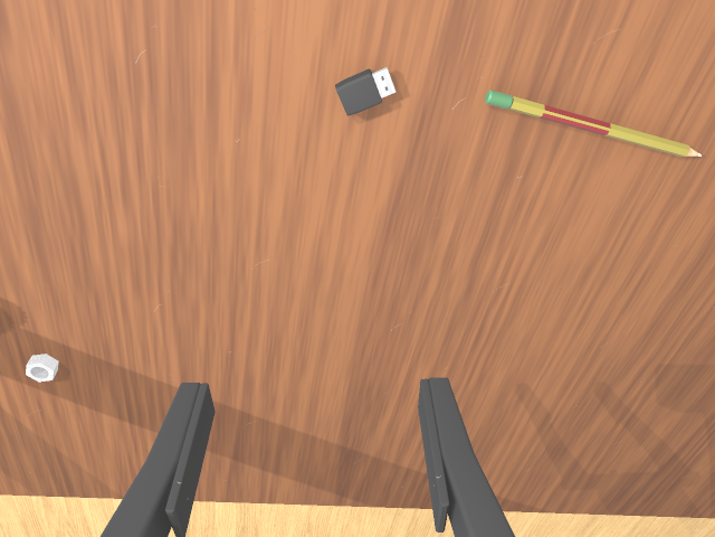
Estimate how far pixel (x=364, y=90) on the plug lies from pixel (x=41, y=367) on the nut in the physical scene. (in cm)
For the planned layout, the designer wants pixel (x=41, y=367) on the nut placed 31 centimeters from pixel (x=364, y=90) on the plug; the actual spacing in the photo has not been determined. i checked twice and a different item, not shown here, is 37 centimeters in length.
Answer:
31.8
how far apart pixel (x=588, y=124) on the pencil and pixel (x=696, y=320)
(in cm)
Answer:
21.8
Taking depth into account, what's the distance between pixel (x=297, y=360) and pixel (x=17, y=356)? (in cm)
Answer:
21.4
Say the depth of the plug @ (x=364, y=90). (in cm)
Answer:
29.2
